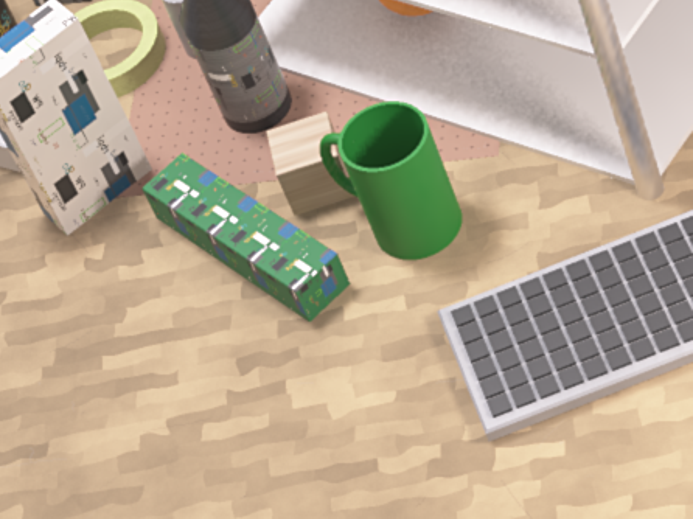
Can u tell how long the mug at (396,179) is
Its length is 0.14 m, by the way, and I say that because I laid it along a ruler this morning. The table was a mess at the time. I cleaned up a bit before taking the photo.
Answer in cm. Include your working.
Physical size = 14.0 cm (your figure)
So the length is 14.0 cm.
